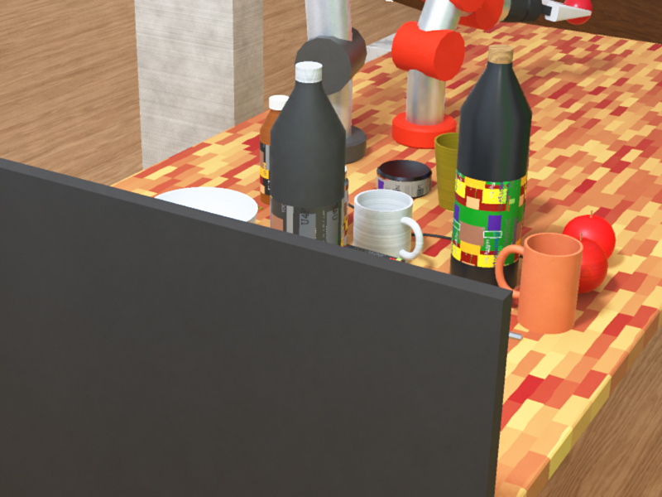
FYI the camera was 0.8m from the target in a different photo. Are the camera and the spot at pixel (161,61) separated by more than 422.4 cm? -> no
